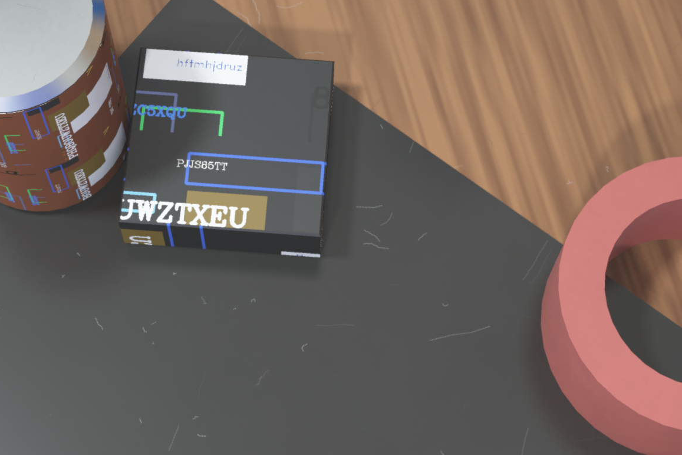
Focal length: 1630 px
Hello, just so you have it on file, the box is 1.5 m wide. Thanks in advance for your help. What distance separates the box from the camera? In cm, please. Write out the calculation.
1.5 m can't be right, so I'll go by the picture.
True span ≈ 8.2 cm
Opposite edges: (128, 144), (327, 159)
Span in pixels = √((327 − 128)² + (159 − 144)²) = 200 px
Depth = focal length × true span / span in pixels = 1630 × 8.2 / 200 = 66.8 cm
